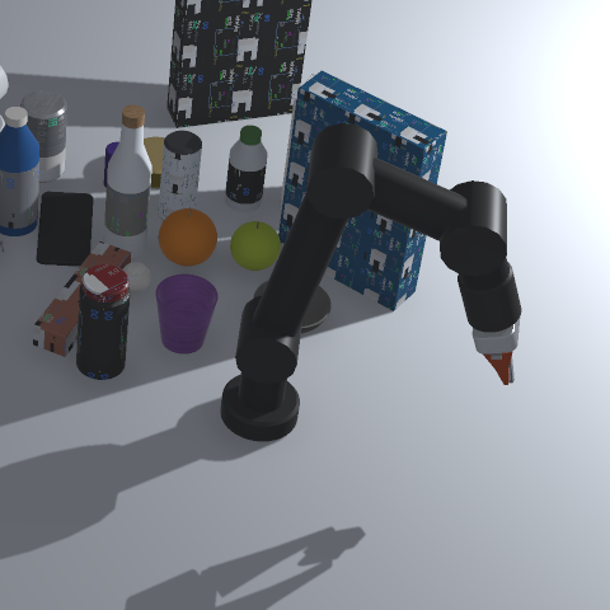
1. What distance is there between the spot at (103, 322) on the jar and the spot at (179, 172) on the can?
0.34 meters.
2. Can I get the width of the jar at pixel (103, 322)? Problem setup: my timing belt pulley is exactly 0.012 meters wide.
0.06 meters.
